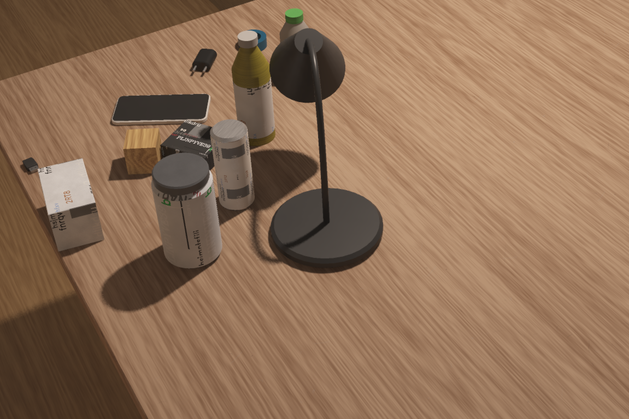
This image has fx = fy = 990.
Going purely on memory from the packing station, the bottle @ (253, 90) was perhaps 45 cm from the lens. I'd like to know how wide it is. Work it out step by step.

Depth ≈ 152.8 cm
Edges: (234, 90), (271, 86)
Size in pixels = √((271 - 234)² + (90 - 86)²) = 37 px
True size = depth · size in pixels / focal length = 152.8 · 37 / 990 = 5.7 cm
